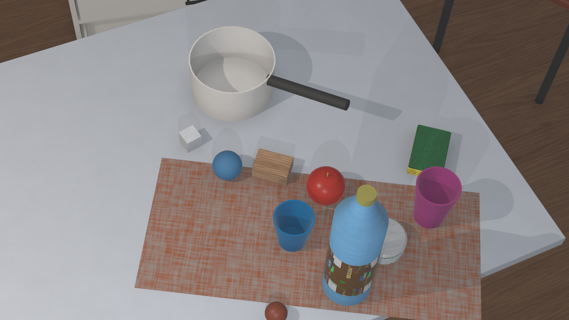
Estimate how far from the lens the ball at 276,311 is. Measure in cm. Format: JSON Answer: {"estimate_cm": 158}
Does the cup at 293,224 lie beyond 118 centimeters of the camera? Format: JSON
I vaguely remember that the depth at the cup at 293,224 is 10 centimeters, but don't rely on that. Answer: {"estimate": true}
